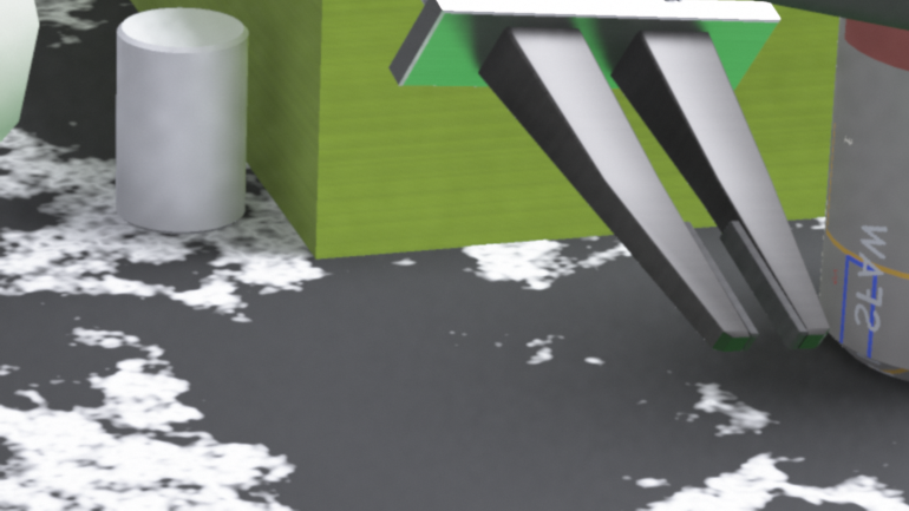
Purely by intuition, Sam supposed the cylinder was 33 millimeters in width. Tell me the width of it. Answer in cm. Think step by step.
Distance ~ 112.9 cm
Opposite edges: (117, 120), (246, 122)
Size in pixels = sqrt((246 - 117)**2 + (122 - 120)**2) = 129 px
Focal length ~ 4050 px
True size = distance * size in pixels / focal length = 112.9 * 129 / 4050 = 3.6 cm
